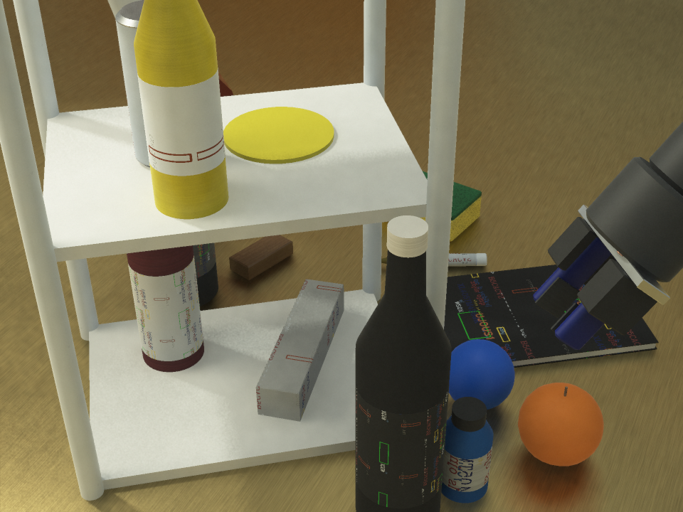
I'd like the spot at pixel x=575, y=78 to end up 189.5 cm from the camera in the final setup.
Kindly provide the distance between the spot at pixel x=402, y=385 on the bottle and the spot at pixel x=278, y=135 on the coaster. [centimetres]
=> 26.7 cm.
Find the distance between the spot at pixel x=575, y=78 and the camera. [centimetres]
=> 162.7 cm.
